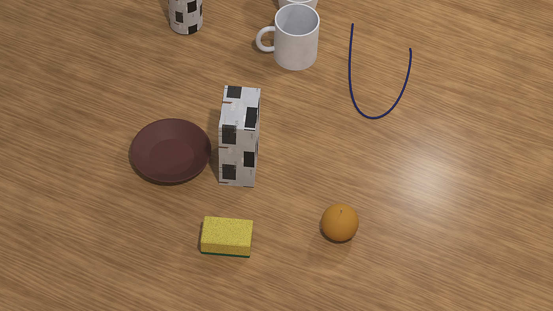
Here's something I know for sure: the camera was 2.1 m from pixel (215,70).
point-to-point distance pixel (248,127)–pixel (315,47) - 0.3 m
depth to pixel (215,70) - 2.1 m
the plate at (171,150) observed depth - 1.99 m
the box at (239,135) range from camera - 1.85 m
